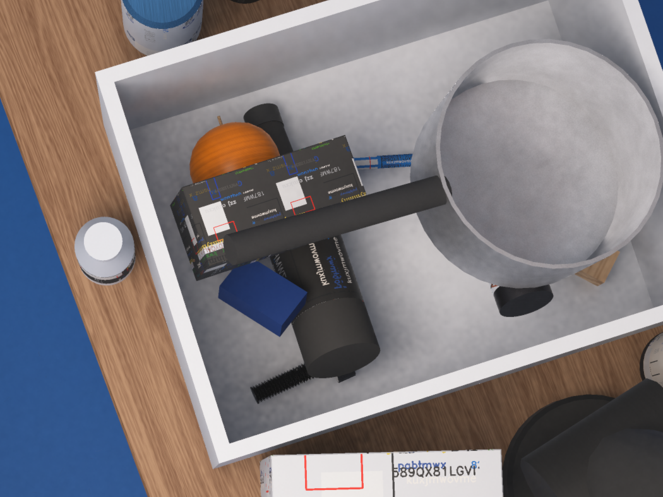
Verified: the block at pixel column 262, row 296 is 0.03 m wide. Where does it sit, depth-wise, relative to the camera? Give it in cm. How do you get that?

True span ~ 3.0 cm (your figure)
Opposite edges: (248, 316), (276, 272)
Span in the image = sqrt((276 - 248)**2 + (316 - 272)**2) = 52 px
Focal length ~ 2180 px
Depth = focal length * true span / span in the image = 2180 * 3.0 / 52 = 125.8 cm
